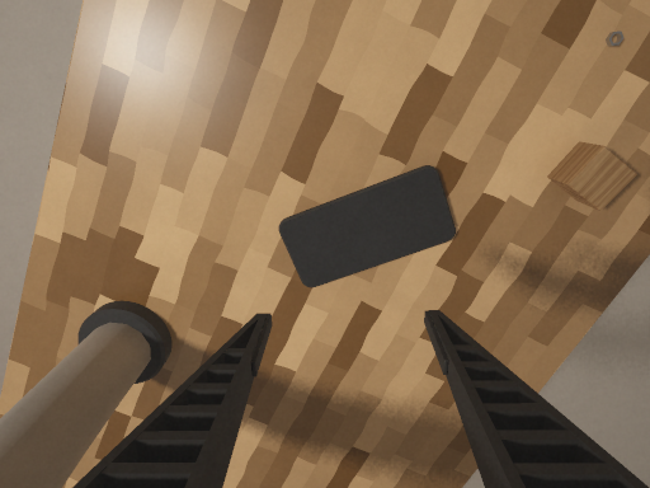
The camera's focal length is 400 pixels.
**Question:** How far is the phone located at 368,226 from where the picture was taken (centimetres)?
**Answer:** 36.4

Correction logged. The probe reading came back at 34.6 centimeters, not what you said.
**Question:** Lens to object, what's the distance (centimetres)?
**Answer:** 34.6

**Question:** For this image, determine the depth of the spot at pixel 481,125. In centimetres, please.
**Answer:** 32.2

